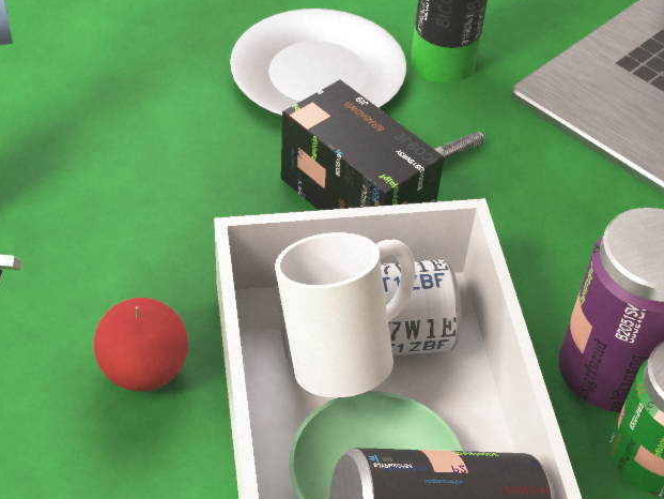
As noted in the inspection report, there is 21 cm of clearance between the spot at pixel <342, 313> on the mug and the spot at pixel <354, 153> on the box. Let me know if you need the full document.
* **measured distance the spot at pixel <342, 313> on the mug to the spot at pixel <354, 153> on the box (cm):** 21
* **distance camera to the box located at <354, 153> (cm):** 90.2
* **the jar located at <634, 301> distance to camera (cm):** 75.7
